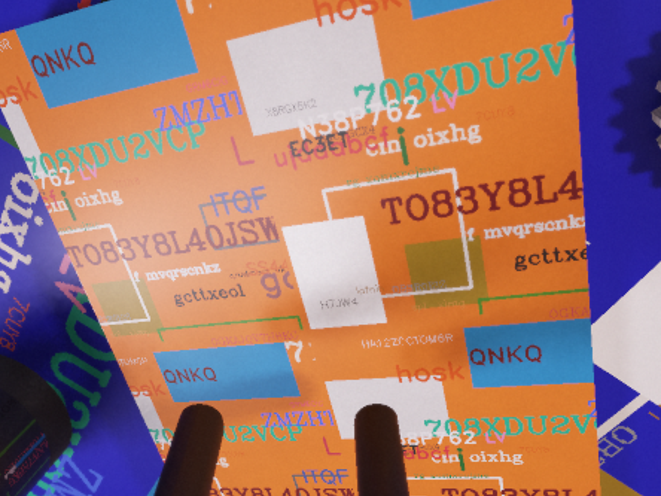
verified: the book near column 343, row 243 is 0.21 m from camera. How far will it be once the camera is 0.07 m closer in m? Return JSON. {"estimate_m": 0.14}
